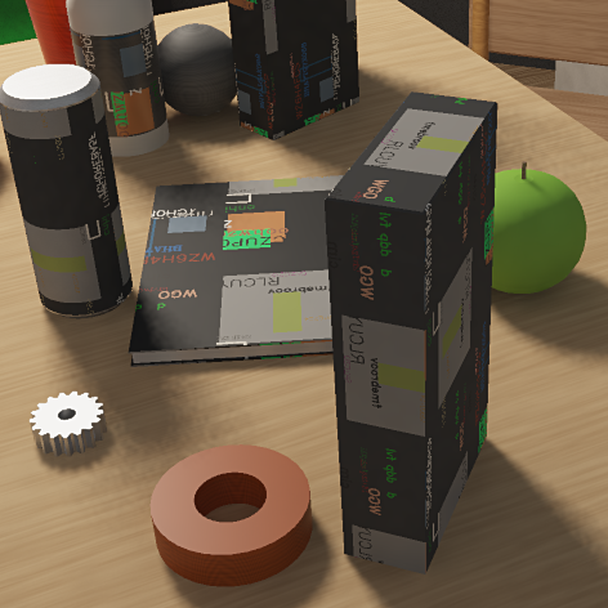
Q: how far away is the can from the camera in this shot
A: ~25.1 in
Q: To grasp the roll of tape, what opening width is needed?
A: ~2.7 in
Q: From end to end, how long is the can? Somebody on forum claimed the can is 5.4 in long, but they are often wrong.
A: ~5.5 in
